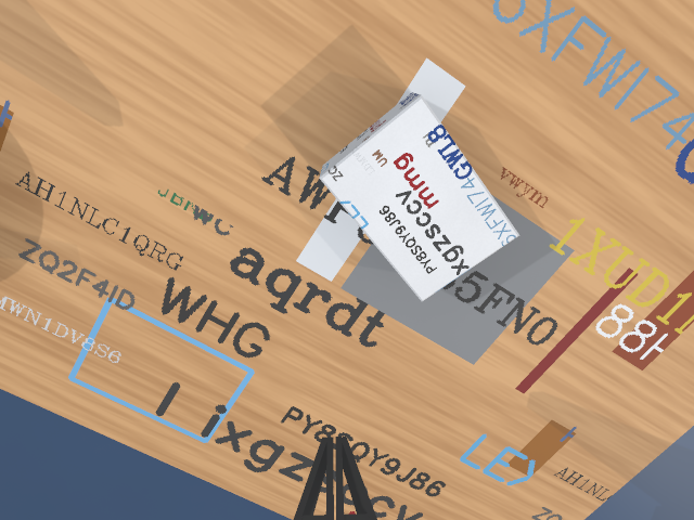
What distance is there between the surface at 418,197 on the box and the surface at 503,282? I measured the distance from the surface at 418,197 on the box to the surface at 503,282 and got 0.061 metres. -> 0.061 metres
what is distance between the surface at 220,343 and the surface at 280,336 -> 0.026 metres
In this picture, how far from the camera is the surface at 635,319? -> 0.189 metres
